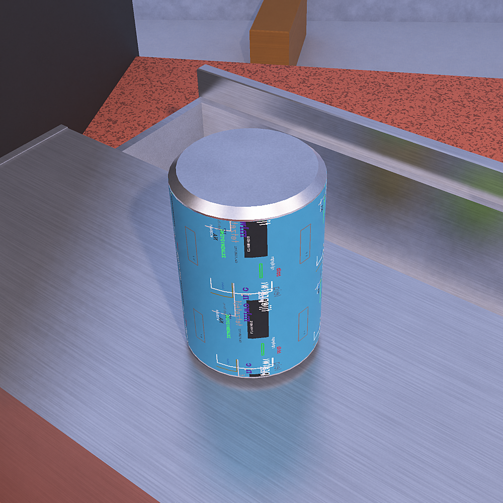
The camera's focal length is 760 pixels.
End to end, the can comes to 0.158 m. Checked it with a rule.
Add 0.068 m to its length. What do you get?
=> Going by the figure you gave, it's 0.226 m.
